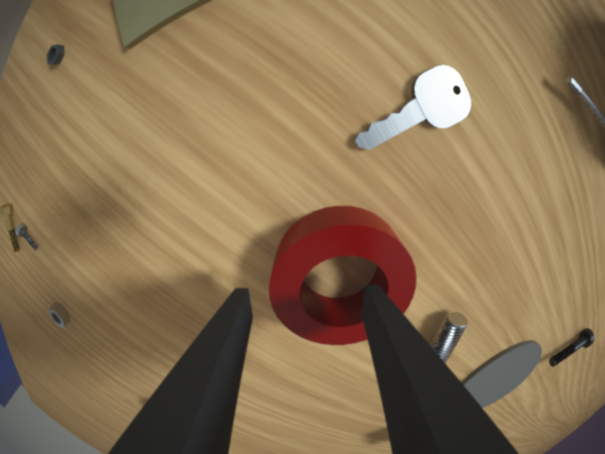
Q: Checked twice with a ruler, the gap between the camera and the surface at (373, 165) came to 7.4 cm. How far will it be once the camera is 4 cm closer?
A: 3.4 cm
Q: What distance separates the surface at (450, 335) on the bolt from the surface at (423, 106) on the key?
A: 8.4 cm
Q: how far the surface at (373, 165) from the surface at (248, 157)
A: 3.7 cm
